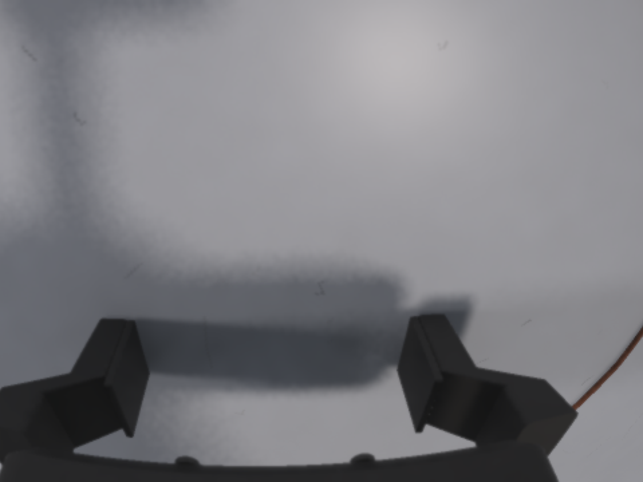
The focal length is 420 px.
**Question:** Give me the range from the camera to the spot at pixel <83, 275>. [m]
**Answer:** 0.106 m

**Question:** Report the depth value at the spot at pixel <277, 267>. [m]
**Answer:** 0.112 m

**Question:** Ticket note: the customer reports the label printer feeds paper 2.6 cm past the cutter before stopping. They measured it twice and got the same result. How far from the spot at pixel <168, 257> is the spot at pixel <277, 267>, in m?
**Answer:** 0.029 m

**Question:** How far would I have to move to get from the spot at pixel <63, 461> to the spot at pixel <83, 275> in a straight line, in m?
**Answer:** 0.059 m

